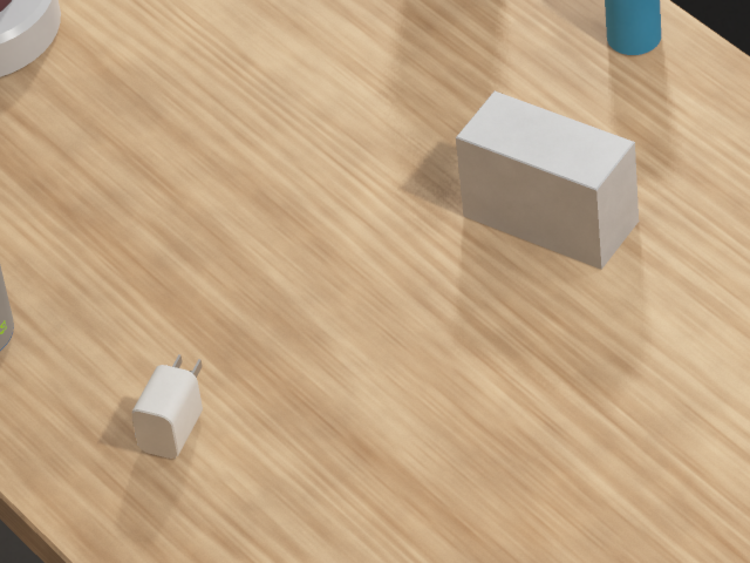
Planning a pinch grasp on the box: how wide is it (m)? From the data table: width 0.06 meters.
0.06 meters

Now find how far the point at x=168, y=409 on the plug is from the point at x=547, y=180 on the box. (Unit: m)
0.2 meters

